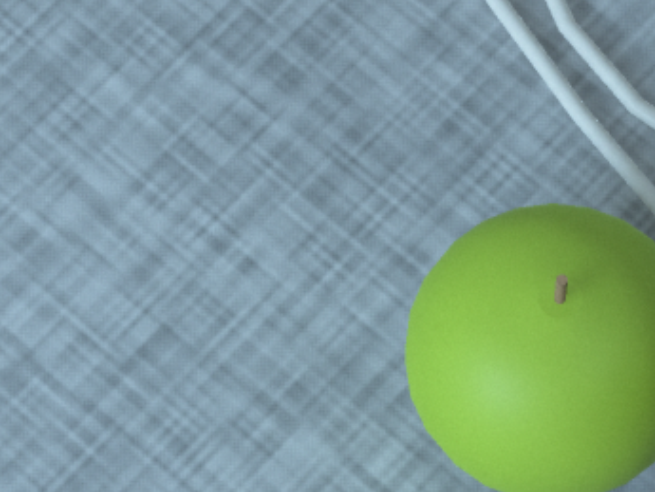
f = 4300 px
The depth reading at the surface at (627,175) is 39.2 inches.
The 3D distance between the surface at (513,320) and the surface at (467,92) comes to 4 inches.
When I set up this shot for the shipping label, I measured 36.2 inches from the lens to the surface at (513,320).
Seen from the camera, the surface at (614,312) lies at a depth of 36.2 inches.
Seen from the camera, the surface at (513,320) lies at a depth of 36.2 inches.
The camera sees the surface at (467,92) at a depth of 39.7 inches.
